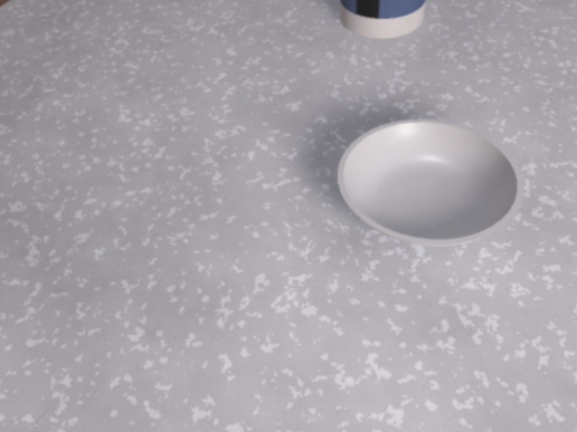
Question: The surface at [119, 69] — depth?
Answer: 0.437 m

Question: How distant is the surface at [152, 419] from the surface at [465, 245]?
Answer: 0.171 m

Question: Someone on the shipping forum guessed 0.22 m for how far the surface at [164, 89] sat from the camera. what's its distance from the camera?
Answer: 0.418 m

